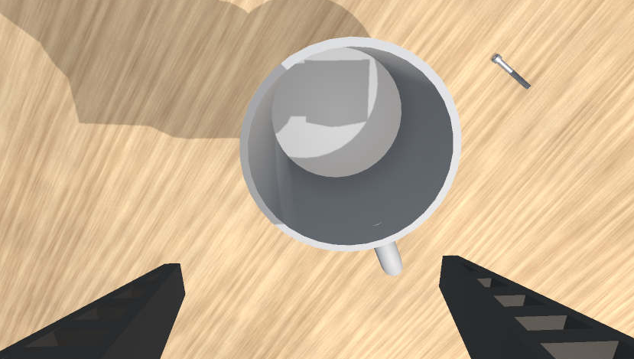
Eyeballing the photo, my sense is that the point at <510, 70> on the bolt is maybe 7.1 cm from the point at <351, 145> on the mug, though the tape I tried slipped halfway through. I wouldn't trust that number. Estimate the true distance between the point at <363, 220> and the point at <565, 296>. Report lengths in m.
It comes to 0.199 m.
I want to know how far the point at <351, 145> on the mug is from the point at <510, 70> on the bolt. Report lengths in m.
They're about 0.098 m apart.
